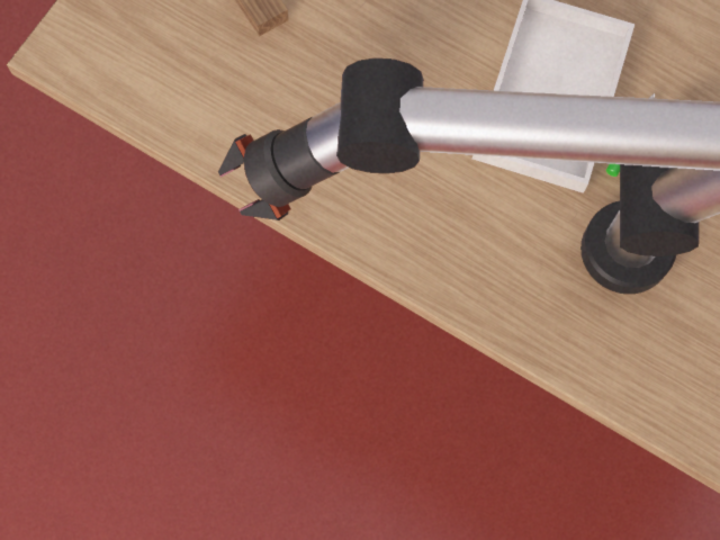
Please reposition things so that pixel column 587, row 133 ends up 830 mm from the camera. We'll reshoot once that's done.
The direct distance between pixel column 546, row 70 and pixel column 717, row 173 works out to 378 mm.
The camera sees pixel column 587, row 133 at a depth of 1099 mm.
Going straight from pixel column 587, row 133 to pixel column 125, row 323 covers 1361 mm.
